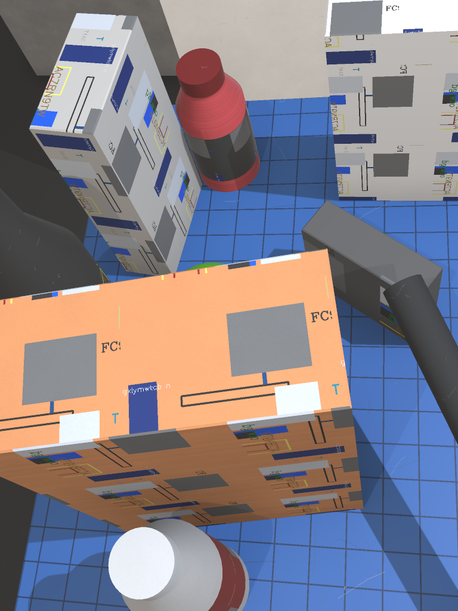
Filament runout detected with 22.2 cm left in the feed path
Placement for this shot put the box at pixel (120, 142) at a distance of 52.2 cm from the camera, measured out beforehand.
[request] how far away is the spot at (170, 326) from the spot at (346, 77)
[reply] About 26.9 cm.
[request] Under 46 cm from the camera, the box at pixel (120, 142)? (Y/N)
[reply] N.
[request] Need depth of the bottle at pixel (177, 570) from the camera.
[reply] About 40.3 cm.
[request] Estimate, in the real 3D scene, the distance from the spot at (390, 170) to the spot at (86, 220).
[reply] About 119.7 cm.
